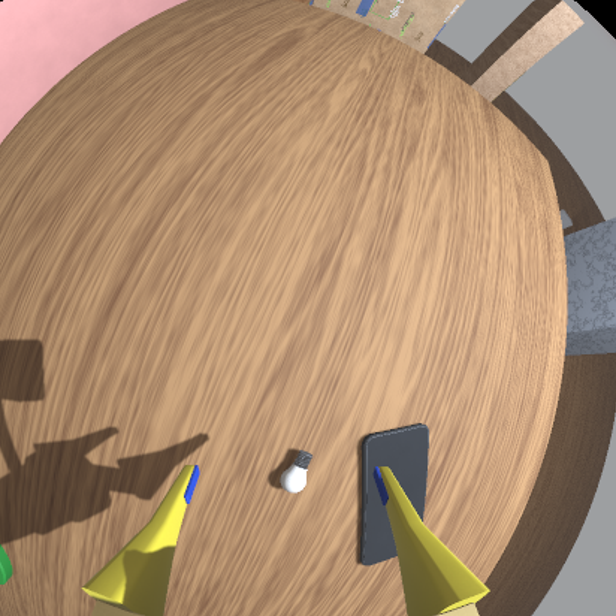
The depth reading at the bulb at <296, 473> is 0.184 metres.
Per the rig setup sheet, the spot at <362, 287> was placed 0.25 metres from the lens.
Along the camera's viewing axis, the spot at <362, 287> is 0.25 metres out.
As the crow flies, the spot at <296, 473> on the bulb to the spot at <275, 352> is 0.097 metres.
